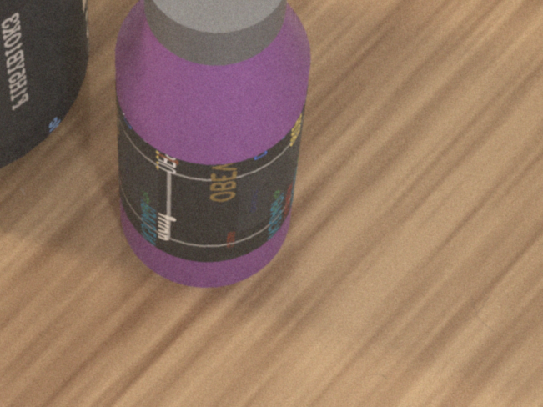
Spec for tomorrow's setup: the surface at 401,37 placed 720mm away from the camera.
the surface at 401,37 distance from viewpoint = 545mm
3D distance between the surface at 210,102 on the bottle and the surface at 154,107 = 14mm
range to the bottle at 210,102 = 434mm
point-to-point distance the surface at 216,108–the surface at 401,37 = 121mm
